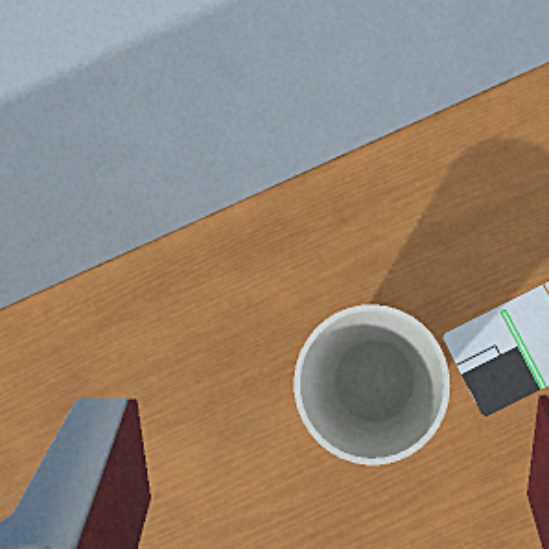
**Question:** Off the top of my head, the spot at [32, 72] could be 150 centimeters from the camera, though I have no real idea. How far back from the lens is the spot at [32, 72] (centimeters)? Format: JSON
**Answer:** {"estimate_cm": 130}

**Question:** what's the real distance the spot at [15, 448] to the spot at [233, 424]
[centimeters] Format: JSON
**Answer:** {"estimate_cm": 13.4}

